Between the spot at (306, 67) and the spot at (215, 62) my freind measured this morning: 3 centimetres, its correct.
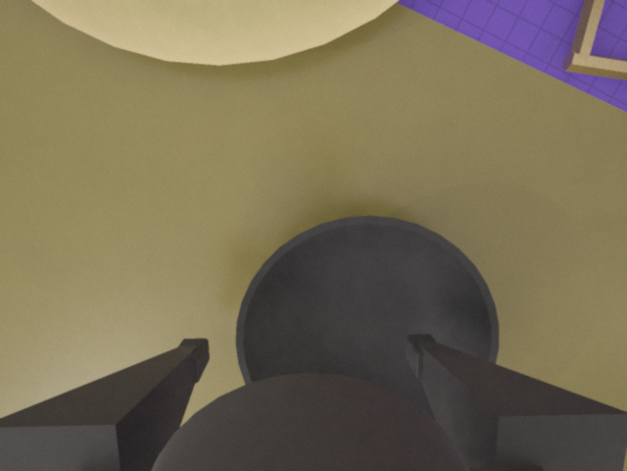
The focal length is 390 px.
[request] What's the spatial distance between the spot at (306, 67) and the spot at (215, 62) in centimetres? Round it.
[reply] 3 centimetres.
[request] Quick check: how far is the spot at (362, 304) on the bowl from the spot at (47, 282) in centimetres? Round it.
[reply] 12 centimetres.
